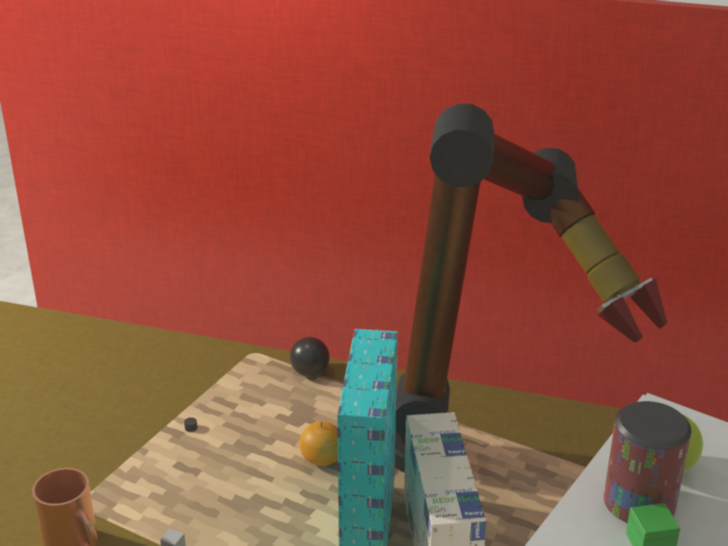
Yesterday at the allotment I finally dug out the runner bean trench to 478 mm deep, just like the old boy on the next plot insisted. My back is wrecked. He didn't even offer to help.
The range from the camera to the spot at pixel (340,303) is 2048 mm.
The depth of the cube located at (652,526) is 1058 mm.
